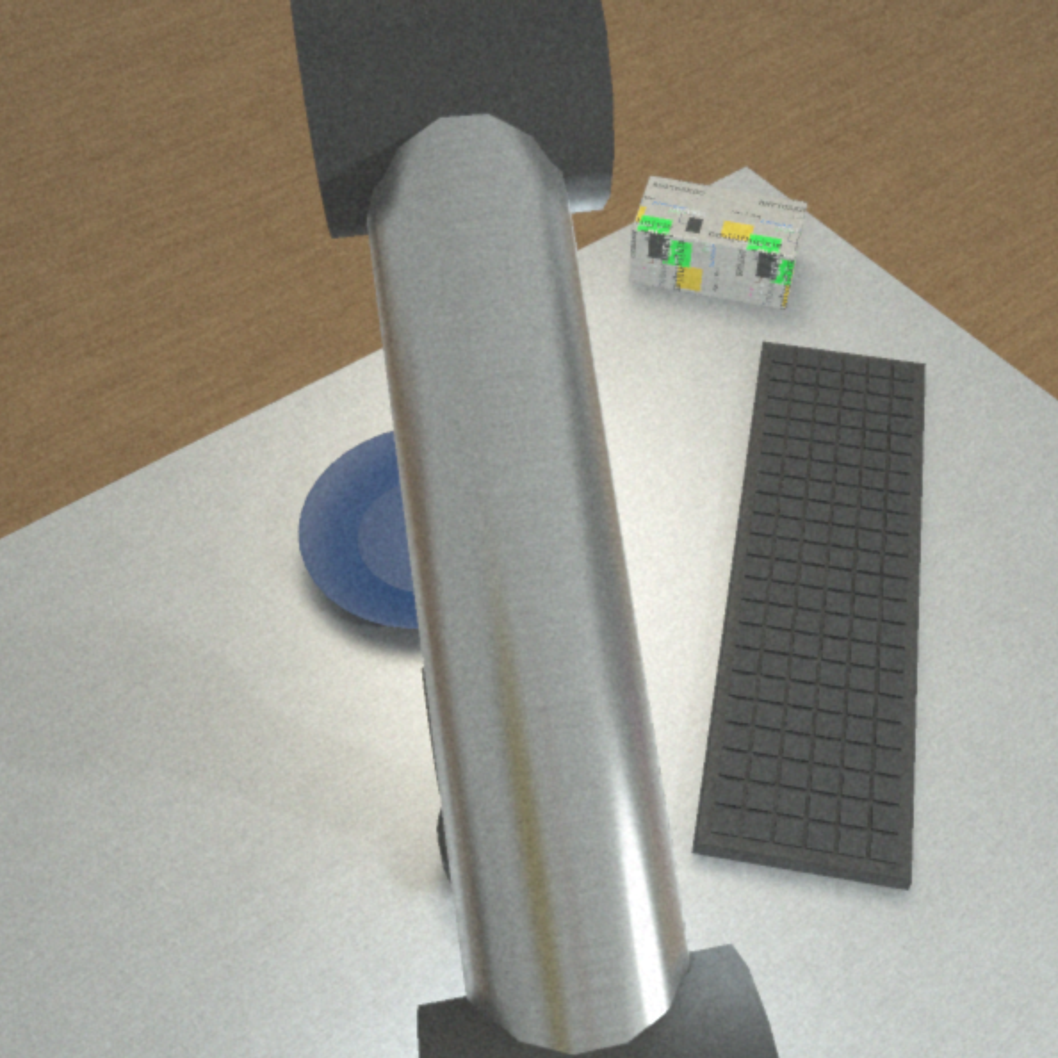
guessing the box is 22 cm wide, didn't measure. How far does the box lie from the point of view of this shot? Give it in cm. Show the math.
Actual size ≈ 8.7 cm
Edge pixels: (705, 293), (724, 190)
Size in pixels = √((724 − 705)² + (293 − 190)²) = 105 px
Focal length ≈ 1260 px
Depth = focal length × actual size ÷ size in pixels = 1260 × 8.7 ÷ 105 = 104.4 cm
